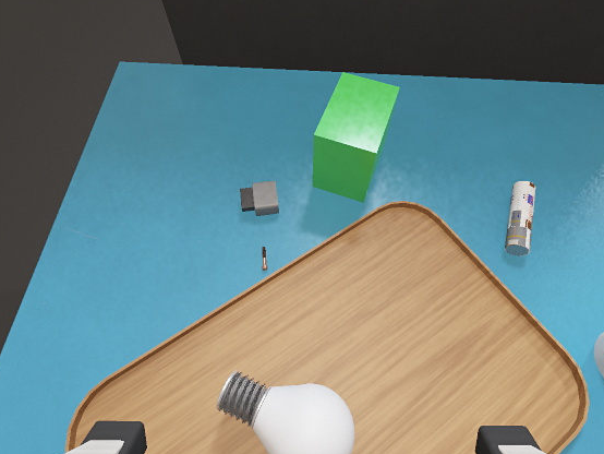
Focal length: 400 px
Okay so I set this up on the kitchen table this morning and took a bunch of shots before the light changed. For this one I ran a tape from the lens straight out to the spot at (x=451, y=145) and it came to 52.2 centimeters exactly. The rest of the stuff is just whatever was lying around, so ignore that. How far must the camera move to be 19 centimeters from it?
33.2 centimeters

